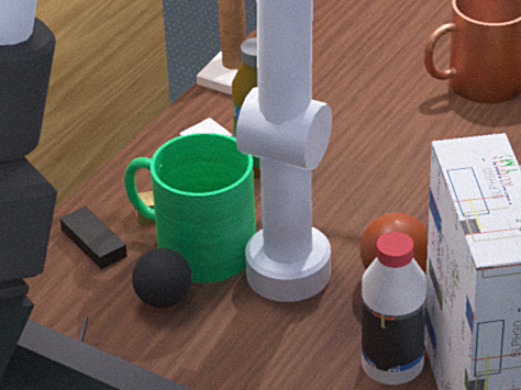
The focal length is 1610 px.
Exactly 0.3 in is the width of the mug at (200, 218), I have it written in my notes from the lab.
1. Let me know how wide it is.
0.3 in can't be right. It looks like about 0.3 feet.
